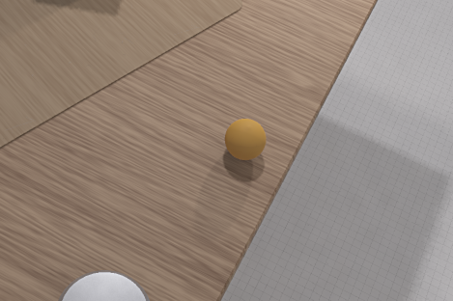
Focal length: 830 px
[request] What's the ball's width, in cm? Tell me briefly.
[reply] For the ball, the width is 4.2 cm.
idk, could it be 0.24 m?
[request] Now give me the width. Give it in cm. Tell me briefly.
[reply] The physical width of the ball comes out to 4.2 cm.
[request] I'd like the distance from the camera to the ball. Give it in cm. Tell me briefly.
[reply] The ball has a depth from the camera of 85.6 cm.
